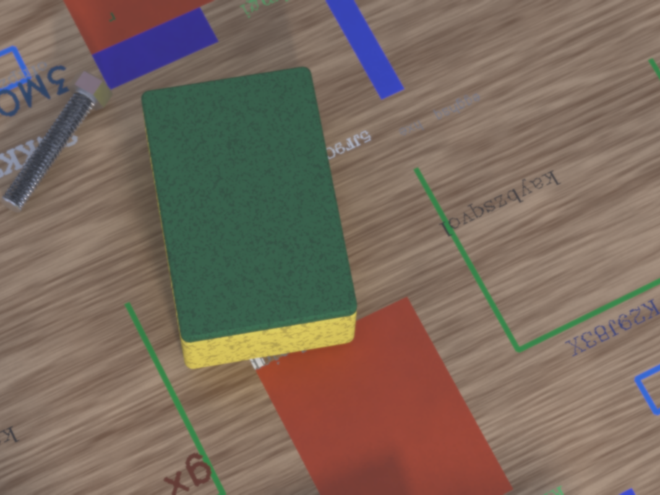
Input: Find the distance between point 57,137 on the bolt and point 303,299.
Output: 5.2 in.
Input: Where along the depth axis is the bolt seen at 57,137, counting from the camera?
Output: 34.8 in.
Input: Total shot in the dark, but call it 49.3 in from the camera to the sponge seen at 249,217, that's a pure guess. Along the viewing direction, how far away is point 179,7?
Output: 36.2 in.
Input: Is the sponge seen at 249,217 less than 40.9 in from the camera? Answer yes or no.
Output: Yes.
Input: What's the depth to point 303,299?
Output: 32.7 in.
